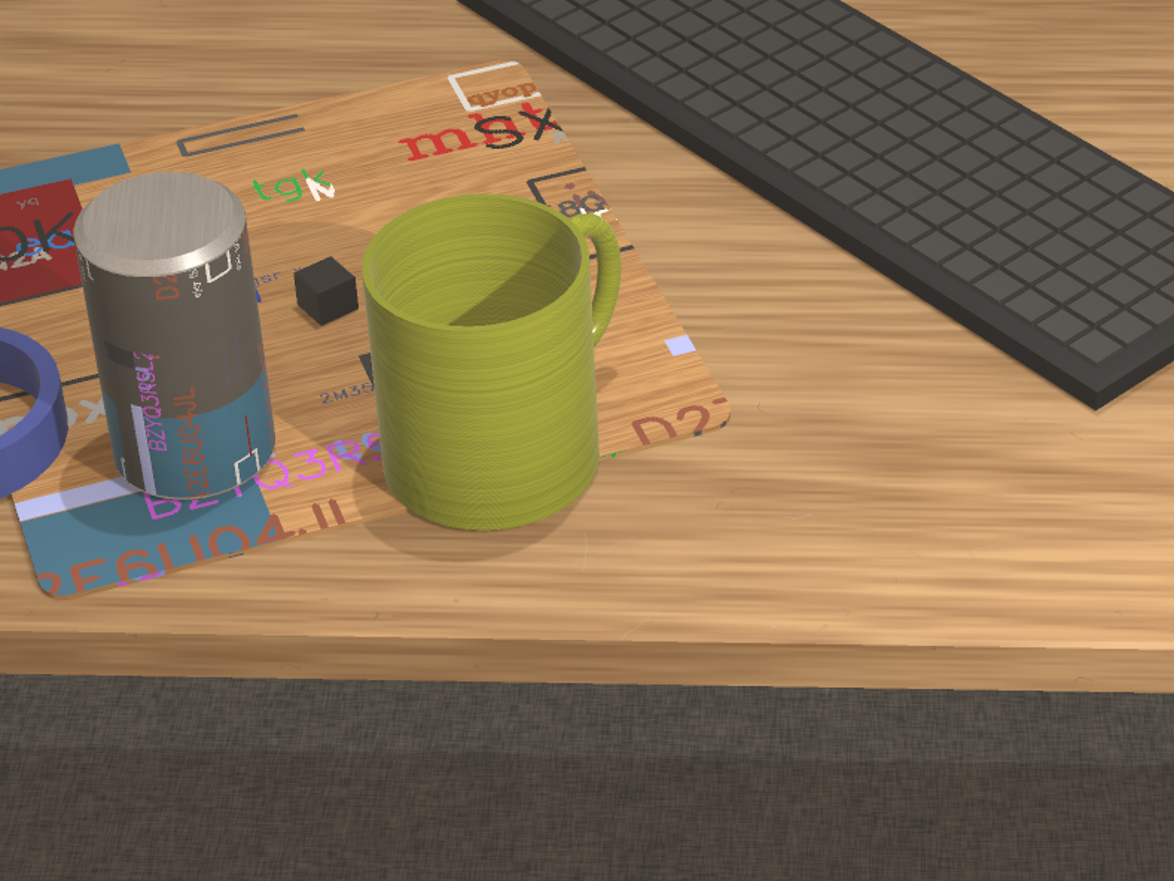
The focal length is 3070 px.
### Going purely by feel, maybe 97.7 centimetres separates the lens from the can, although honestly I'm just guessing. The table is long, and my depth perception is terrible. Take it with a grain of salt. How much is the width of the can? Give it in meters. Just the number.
0.064

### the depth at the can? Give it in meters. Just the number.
1.185

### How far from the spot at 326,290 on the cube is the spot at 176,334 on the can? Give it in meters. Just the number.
0.143

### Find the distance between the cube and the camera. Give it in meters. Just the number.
1.321

